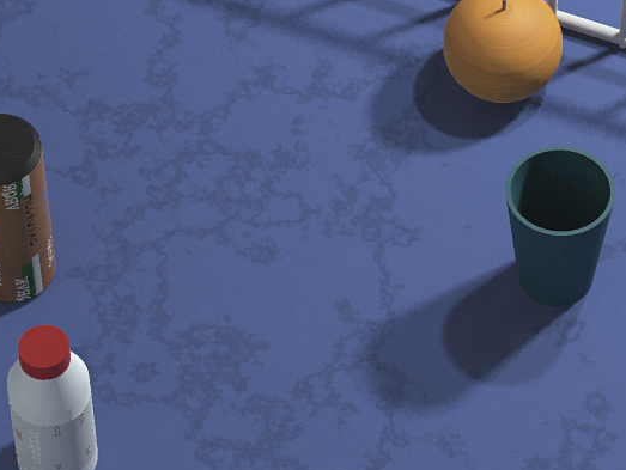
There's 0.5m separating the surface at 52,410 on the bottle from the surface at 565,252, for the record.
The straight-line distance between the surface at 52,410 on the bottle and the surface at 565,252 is 0.5m.
